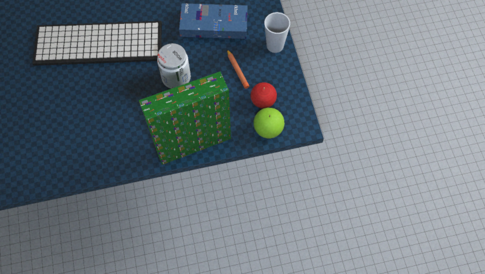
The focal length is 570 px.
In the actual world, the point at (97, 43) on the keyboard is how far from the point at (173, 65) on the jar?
0.29 meters
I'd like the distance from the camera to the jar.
1.46 meters
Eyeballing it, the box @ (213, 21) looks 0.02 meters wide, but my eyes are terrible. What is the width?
0.1 meters
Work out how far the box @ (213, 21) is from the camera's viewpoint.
1.61 meters
